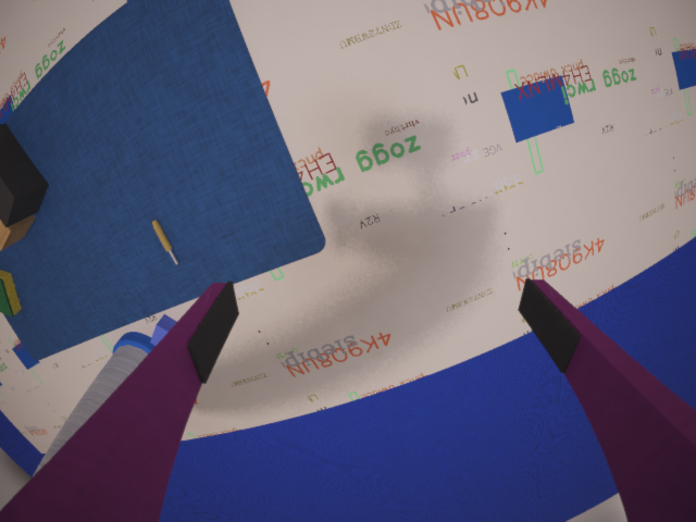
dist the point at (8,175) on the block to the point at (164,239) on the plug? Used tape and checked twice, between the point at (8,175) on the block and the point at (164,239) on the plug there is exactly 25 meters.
I think there's been a mix-up: it looks like 0.227 meters, not 25 meters.
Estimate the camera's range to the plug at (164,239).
approximately 0.315 meters
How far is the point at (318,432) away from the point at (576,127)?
approximately 1.469 meters
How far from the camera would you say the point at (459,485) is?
approximately 1.651 meters
